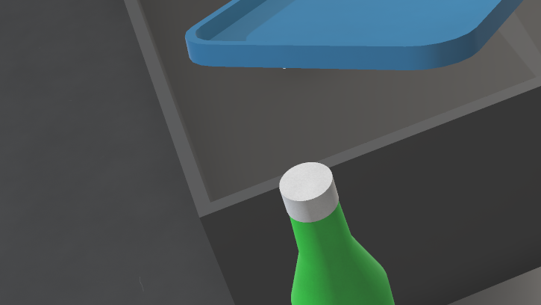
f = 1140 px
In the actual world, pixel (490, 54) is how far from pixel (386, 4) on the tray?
7.4 inches
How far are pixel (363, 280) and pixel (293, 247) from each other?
4 inches
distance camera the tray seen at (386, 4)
34.5 inches
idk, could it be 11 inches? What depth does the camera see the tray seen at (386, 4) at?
34.5 inches
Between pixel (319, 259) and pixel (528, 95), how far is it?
7.5 inches
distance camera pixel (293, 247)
29.7 inches
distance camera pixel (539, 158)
30.2 inches
